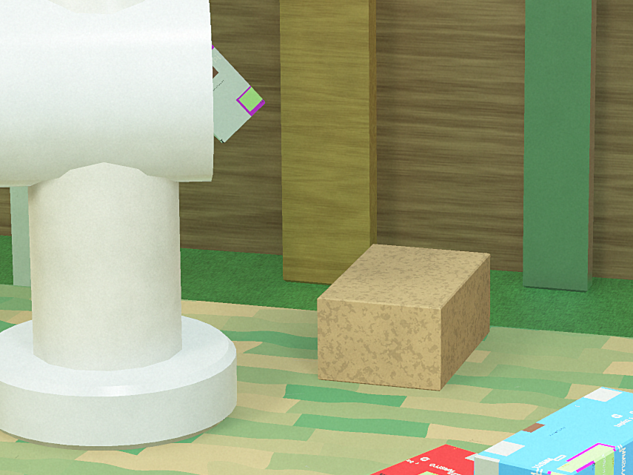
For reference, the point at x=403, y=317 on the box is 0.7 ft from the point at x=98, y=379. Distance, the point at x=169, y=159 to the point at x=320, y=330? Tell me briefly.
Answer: I get 0.6 ft.
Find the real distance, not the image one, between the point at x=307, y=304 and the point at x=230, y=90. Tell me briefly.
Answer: I get 9.7 ft.
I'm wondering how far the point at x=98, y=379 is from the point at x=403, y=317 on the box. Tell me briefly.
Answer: It comes to 0.7 ft.
